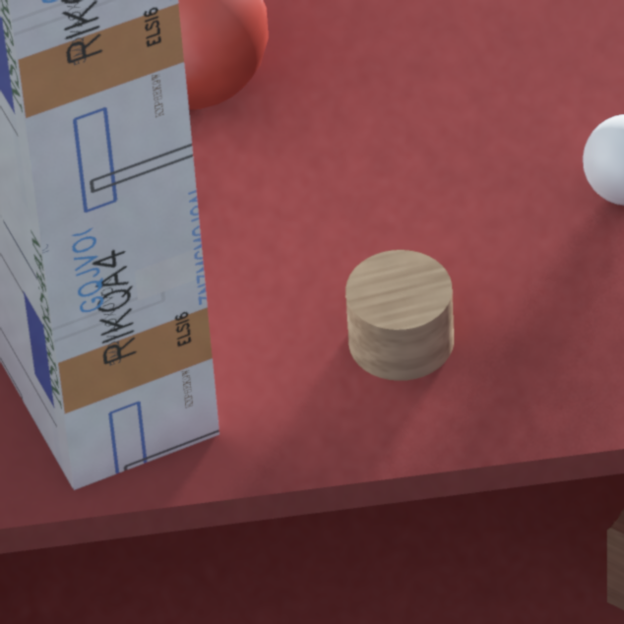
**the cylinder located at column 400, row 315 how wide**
Approx. 0.04 m.

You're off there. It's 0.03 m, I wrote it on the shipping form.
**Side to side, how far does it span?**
0.03 m.

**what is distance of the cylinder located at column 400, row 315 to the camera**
Approx. 1.41 m.

